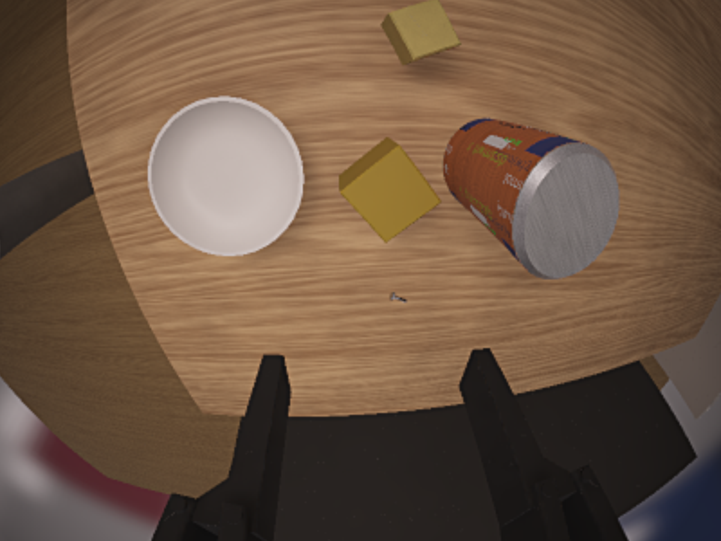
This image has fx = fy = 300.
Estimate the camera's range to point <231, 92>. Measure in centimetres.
17.2 cm

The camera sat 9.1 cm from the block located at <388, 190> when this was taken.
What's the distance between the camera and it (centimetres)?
9.1 cm

